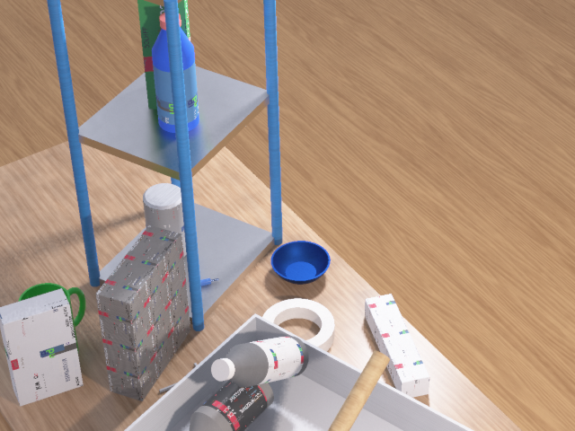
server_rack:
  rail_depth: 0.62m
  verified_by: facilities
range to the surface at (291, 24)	4.2m
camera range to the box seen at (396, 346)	2.1m
